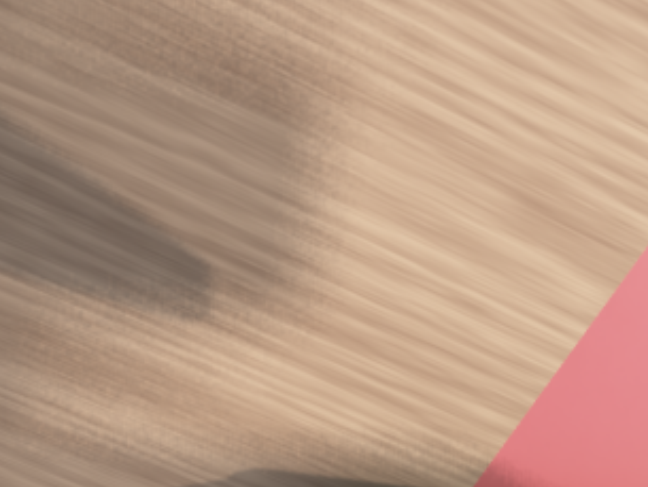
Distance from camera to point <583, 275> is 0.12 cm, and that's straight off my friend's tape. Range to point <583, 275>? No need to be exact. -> Roughly 0.12 m. The 0.12 cm figure must have the wrong number or unit.
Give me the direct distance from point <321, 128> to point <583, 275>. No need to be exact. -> 0.05 m.
